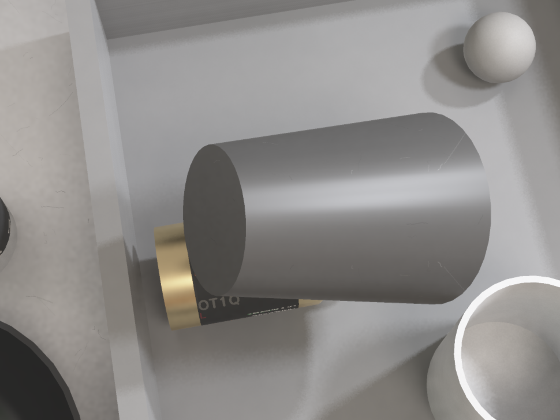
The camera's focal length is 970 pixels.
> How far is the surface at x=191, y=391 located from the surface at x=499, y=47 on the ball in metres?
0.247
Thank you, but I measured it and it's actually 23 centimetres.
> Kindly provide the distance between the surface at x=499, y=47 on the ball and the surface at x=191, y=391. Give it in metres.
0.23
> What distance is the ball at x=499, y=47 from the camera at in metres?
0.493
